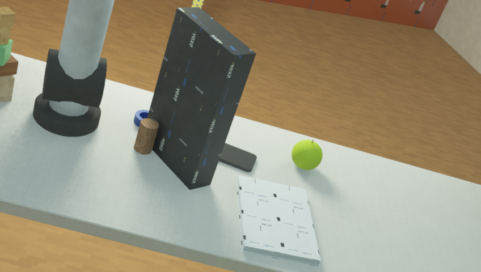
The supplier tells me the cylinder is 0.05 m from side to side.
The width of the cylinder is 0.05 m.
